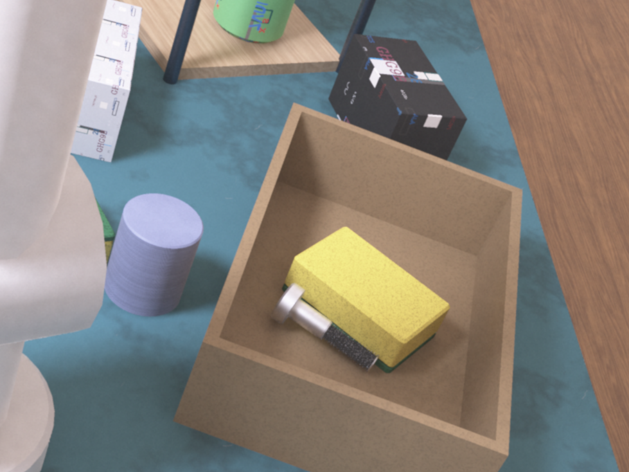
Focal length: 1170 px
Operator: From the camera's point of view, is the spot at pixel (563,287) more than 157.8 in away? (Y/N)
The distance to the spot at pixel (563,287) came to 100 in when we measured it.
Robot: N.
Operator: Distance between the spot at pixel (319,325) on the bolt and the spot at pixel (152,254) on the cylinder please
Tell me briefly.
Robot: 5.9 in
